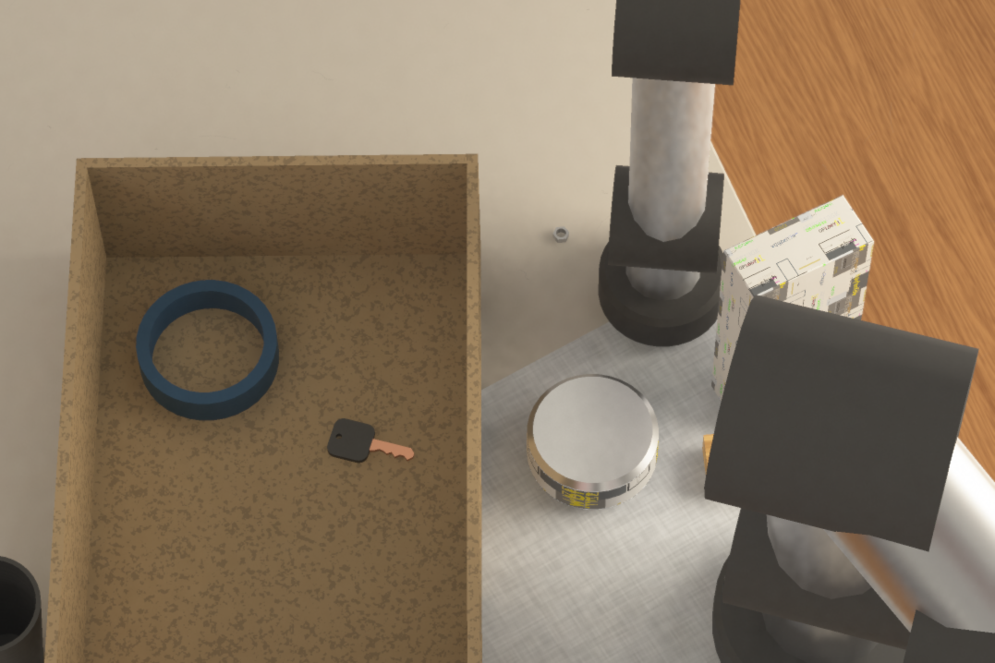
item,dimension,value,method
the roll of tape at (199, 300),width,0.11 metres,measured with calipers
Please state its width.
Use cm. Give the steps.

Physical span = 11.0 cm (from the question)
No estimate is needed, so the answer is 11.0 cm.
